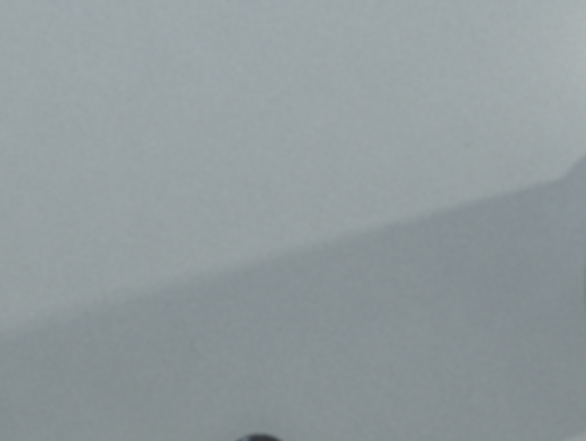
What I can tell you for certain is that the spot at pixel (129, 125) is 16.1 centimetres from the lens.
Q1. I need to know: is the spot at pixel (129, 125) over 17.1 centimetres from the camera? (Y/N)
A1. N.

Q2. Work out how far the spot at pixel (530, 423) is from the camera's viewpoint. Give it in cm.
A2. ~20.7 centimetres.

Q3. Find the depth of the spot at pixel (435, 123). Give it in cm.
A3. ~19 centimetres.

